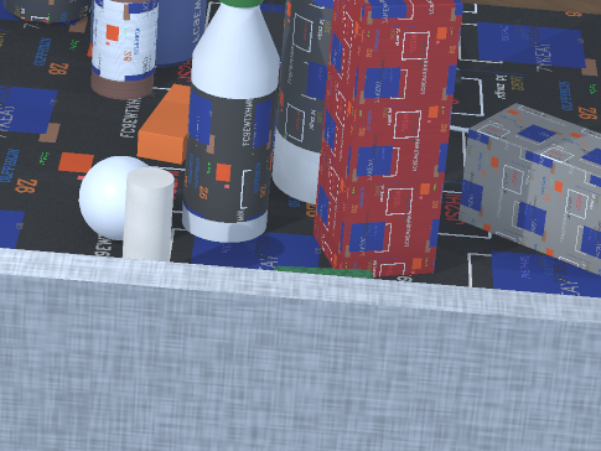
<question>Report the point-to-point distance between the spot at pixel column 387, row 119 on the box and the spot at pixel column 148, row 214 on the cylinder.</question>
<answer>roughly 17 centimeters</answer>
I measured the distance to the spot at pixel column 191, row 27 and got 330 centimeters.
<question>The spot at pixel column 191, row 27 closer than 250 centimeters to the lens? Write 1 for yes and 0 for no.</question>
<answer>0</answer>
